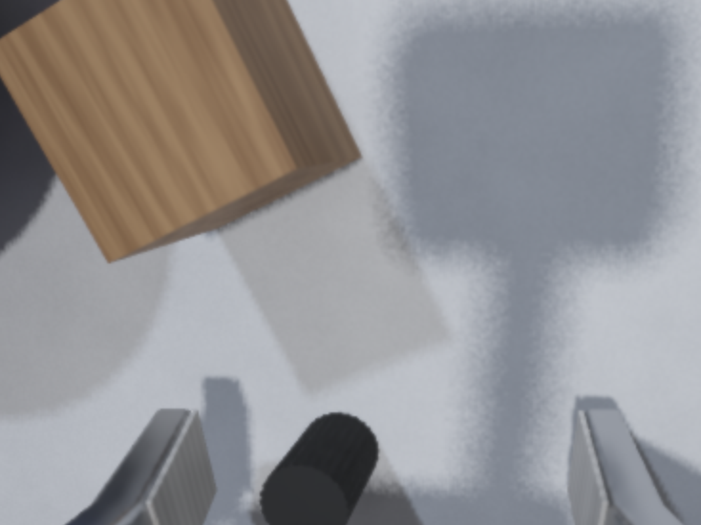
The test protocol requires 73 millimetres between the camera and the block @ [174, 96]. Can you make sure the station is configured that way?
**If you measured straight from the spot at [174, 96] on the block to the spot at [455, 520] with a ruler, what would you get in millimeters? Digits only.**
96

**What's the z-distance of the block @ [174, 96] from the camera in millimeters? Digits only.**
96

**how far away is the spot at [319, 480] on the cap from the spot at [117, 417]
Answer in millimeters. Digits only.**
58

